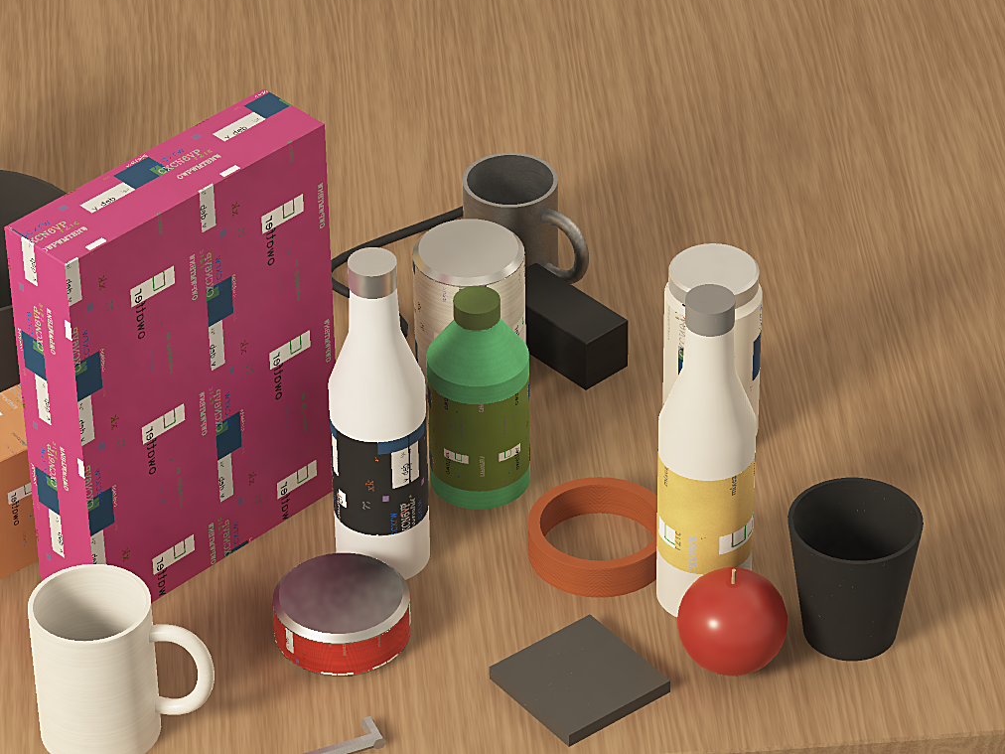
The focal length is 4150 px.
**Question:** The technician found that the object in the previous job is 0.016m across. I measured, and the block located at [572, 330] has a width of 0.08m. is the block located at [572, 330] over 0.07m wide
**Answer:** Yes

